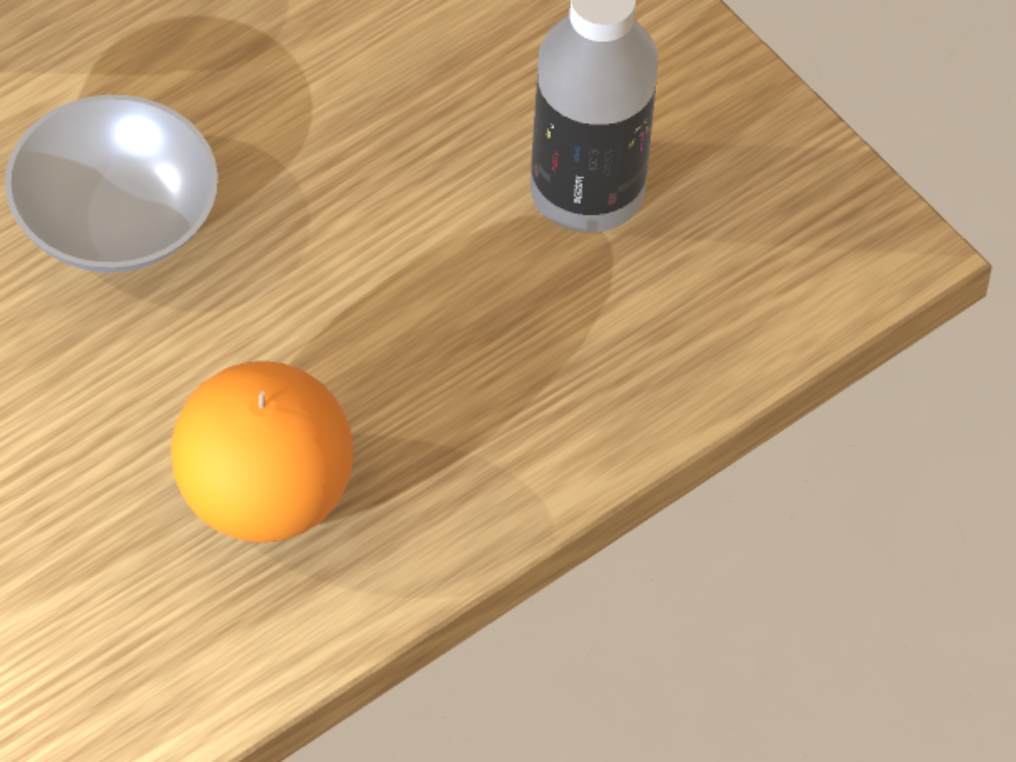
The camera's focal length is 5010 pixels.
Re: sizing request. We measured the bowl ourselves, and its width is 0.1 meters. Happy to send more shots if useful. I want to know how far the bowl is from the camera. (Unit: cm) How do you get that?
Physical span = 10.0 cm (your figure)
Edges: (5, 184), (216, 184)
Span in pixels = 216 − 5 = 211 px
Depth = focal length × physical span / span in pixels = 5010 × 10.0 / 211 = 237.4 cm
